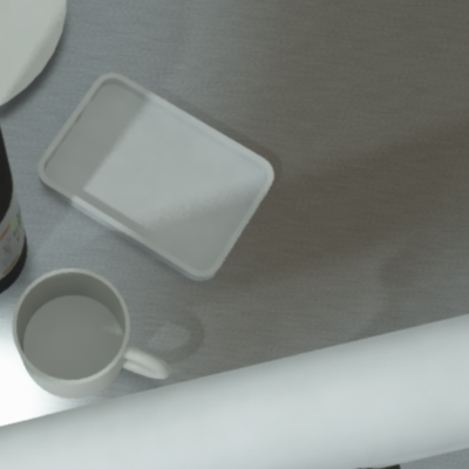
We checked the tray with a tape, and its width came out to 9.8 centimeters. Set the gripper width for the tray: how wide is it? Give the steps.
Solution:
Actual size = 9.8 cm, as given
Answer: 9.8 cm
